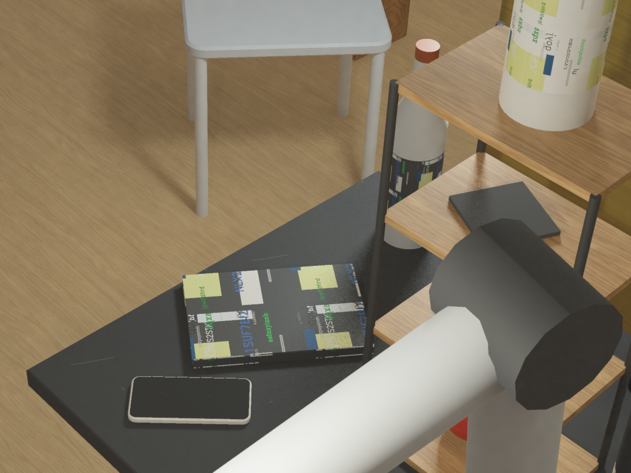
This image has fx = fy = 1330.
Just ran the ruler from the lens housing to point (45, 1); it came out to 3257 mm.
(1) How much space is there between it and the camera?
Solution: The stated value is 3257 mm.
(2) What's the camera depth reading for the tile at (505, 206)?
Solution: It's 1178 mm away.
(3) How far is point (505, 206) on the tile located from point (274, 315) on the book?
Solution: It comes to 368 mm.
